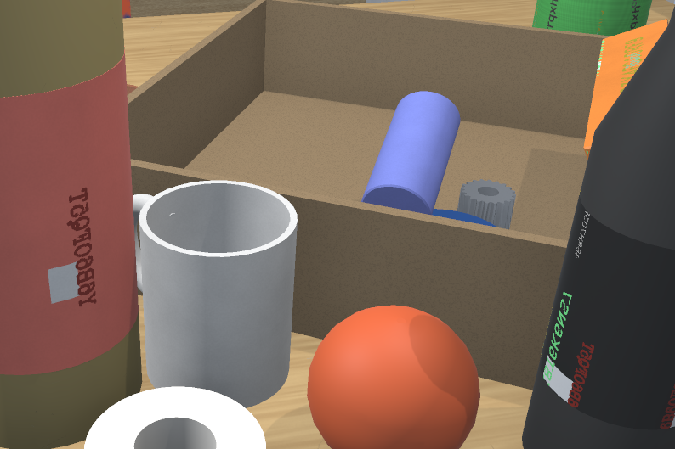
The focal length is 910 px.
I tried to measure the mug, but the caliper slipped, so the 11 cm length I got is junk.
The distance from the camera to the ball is 32 cm.
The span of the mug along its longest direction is 10 cm.
